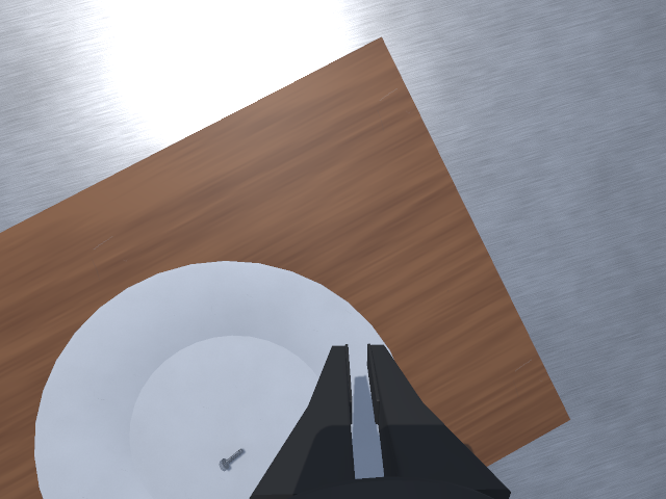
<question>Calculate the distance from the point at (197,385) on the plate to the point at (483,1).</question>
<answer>32.4 centimeters</answer>
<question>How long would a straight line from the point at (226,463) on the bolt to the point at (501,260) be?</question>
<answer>23.4 centimeters</answer>
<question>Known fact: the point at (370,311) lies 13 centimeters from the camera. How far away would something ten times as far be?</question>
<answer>130 centimeters</answer>
